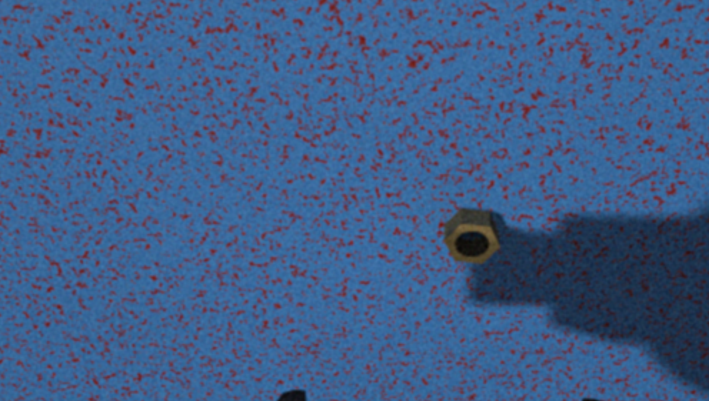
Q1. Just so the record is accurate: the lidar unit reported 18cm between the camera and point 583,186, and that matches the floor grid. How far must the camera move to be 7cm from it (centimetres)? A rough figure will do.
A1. It works out to 11cm.

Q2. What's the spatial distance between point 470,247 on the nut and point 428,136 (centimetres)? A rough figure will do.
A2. 3cm

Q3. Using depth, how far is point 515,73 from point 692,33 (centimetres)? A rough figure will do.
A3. Straight line: 4cm.

